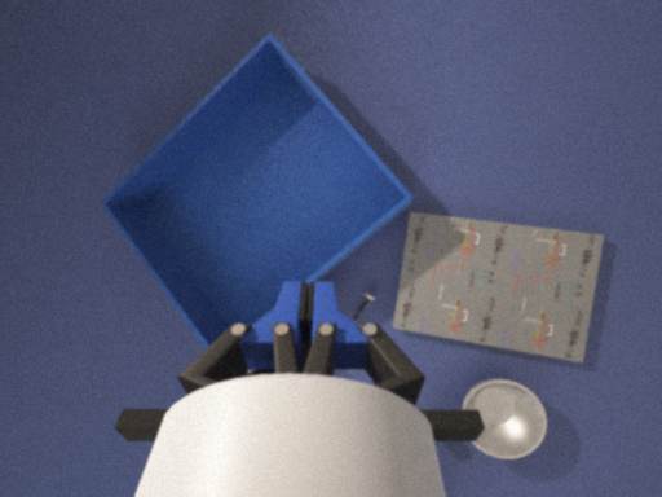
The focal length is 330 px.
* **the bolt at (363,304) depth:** 41 cm
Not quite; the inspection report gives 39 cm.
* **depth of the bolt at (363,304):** 39 cm
